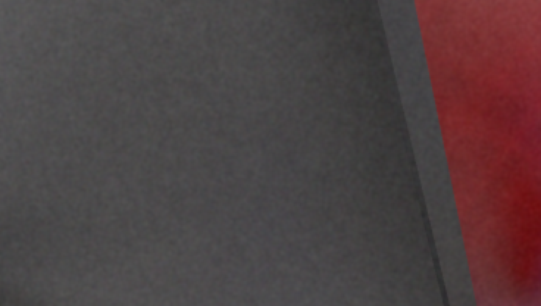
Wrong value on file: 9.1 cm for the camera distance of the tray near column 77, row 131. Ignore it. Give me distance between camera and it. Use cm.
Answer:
8.2 cm
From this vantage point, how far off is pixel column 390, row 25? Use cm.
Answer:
4.1 cm
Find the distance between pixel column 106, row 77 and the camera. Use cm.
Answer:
7.7 cm
